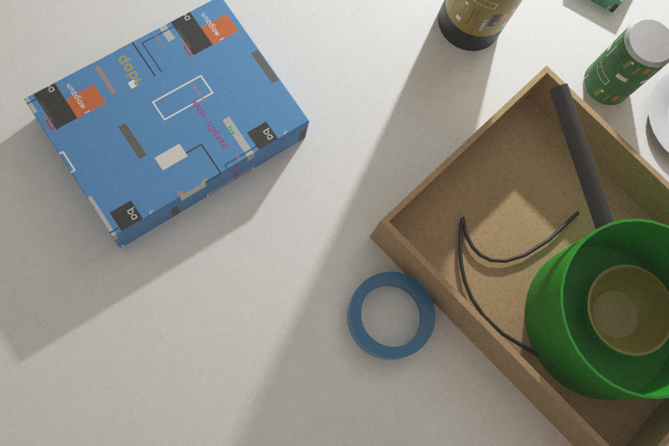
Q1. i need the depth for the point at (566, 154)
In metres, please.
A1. 1.007

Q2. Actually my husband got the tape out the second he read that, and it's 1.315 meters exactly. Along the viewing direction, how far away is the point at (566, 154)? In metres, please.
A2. 1.315

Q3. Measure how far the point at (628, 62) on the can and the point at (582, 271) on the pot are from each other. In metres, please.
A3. 0.345

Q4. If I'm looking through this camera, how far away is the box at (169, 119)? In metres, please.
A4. 1.166

